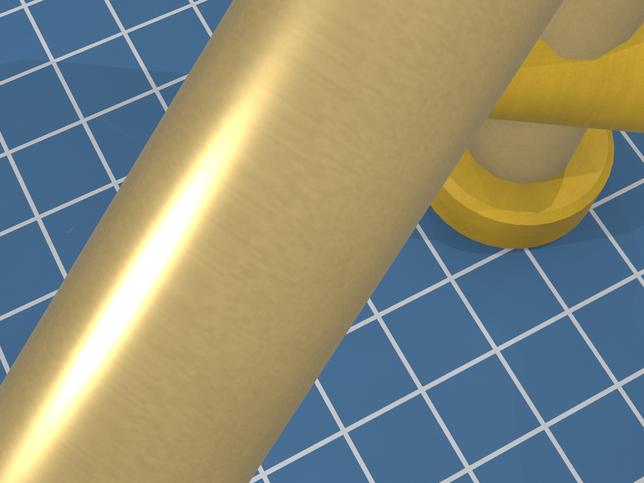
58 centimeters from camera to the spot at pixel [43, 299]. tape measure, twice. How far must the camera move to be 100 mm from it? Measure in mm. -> 480
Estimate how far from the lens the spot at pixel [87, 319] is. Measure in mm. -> 225
